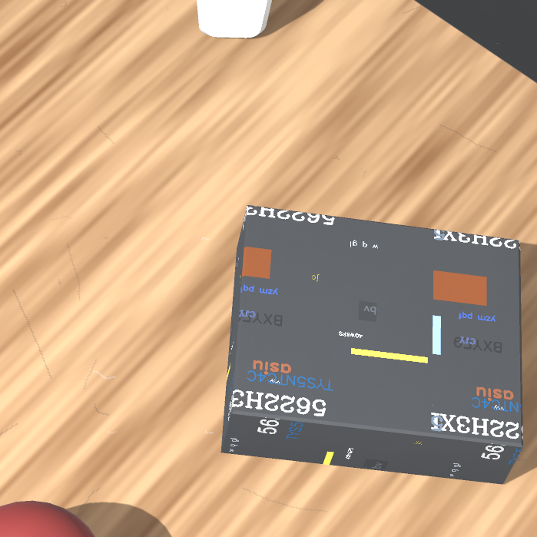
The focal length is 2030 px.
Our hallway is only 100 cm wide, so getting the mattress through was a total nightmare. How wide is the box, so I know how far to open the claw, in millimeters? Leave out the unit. 90
